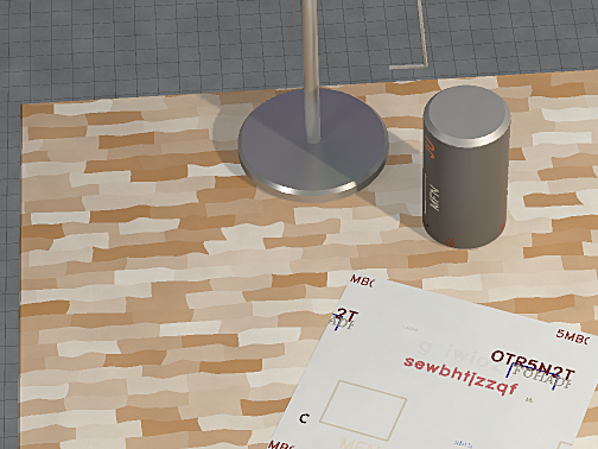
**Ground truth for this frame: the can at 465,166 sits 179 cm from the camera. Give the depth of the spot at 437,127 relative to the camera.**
Around 178 cm

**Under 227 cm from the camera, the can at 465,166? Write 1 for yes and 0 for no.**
1

